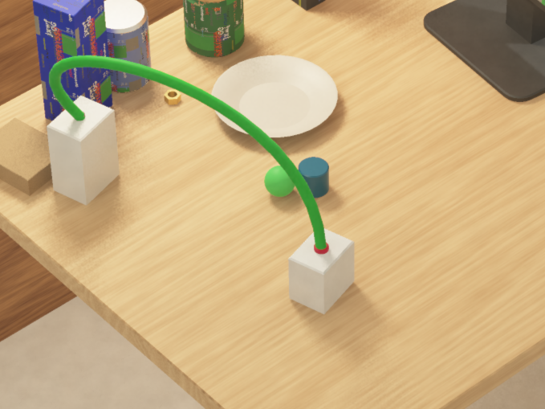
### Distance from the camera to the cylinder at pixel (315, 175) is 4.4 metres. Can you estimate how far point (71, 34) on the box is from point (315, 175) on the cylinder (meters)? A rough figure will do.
0.5 metres

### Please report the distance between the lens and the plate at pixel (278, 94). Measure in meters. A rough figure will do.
4.6 metres

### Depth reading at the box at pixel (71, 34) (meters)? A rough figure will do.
4.4 metres

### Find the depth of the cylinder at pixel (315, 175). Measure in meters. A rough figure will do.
4.4 metres

